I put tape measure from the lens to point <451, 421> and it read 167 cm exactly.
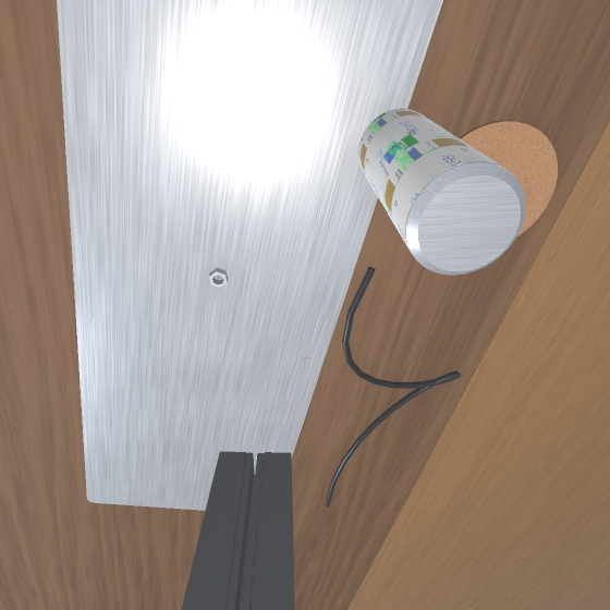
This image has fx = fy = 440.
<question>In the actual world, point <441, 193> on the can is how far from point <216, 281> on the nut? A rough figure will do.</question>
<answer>24 cm</answer>
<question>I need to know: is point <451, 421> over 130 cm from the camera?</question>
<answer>Yes</answer>
